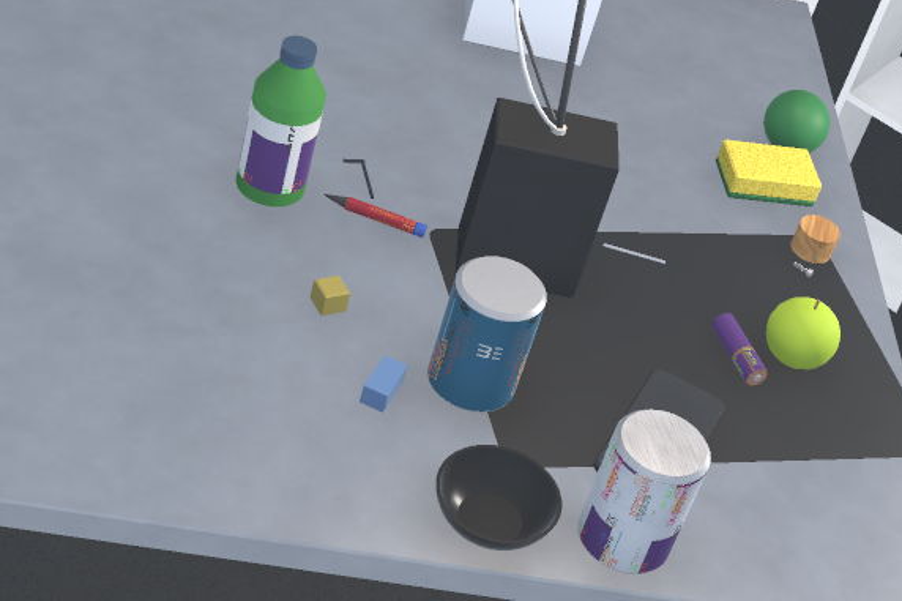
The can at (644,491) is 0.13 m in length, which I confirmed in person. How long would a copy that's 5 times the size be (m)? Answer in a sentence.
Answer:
That comes to 0.65 m.
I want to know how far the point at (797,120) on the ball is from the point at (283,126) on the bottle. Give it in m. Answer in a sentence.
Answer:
A string stretched from the point at (797,120) on the ball to the point at (283,126) on the bottle would measure 0.57 m.
